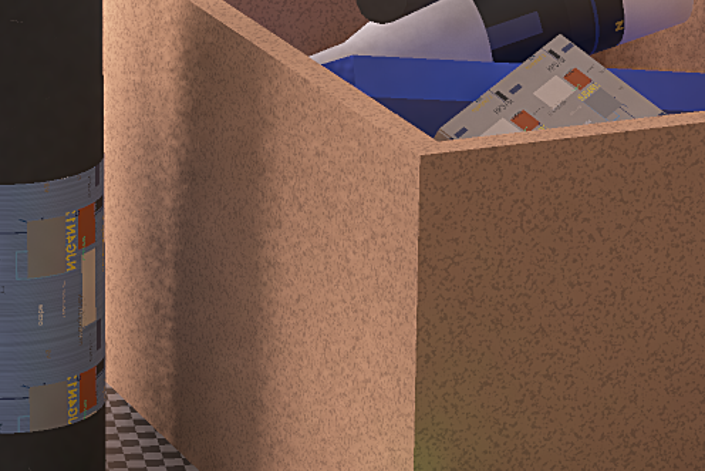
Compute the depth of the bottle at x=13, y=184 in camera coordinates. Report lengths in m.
1.67

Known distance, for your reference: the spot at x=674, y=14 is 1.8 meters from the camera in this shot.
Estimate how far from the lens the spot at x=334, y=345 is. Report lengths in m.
1.47

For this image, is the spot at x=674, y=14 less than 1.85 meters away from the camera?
yep

